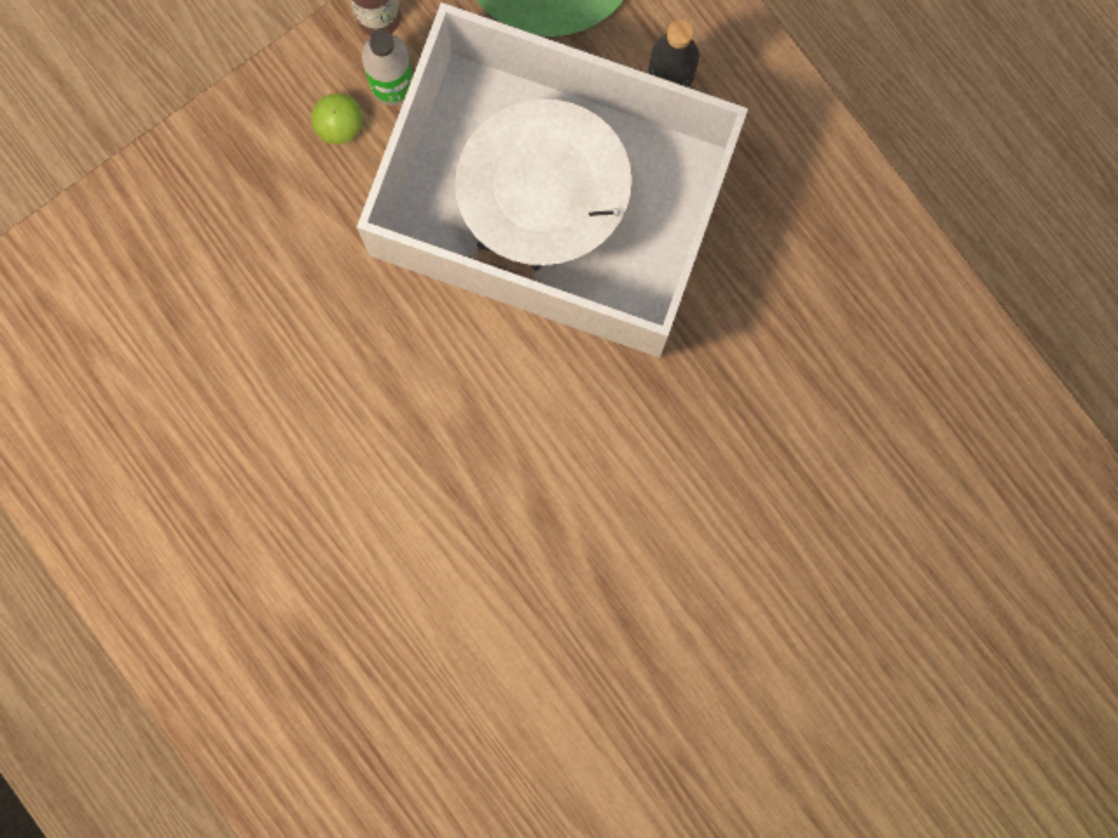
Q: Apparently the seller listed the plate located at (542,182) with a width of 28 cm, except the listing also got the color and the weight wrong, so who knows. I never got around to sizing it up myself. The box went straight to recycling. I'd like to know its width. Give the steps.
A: Depth ≈ 245.1 cm
Edge pixels: (456, 182), (629, 182)
Size in pixels = 629 - 456 = 173 px
Focal length ≈ 1960 px
Actual size = depth × size in pixels / focal length = 245.1 × 173 / 1960 = 21.6 cm
